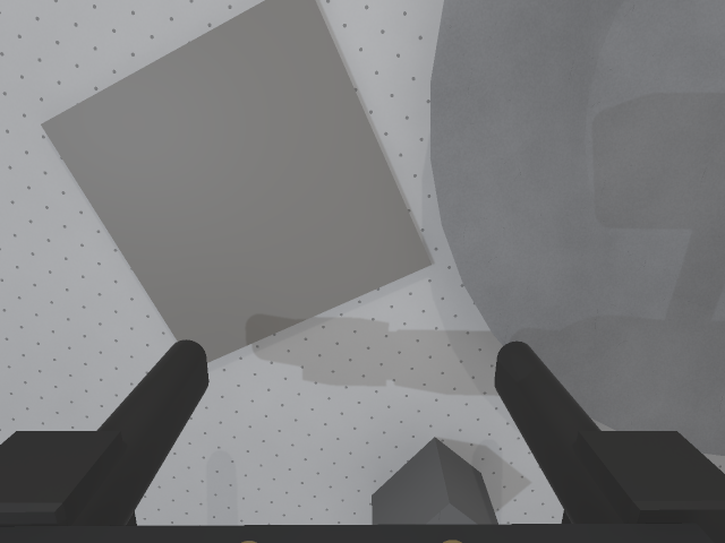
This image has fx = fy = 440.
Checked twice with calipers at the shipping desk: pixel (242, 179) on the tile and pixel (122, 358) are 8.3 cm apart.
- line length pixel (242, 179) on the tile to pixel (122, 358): 8.3 cm
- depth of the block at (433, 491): 14.8 cm
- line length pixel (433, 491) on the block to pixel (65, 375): 14.2 cm
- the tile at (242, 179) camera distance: 14.1 cm
